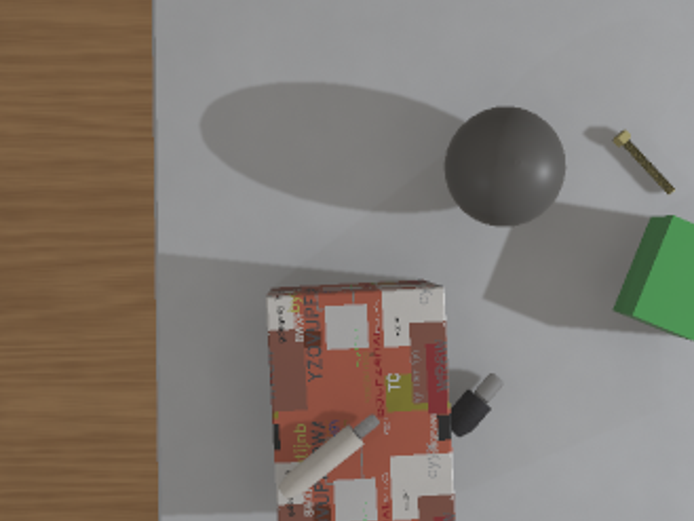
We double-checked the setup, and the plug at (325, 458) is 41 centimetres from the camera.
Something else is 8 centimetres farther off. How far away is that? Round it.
49 centimetres.

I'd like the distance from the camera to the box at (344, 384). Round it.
Roughly 42 centimetres.

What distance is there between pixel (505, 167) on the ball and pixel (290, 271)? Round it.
Roughly 12 centimetres.

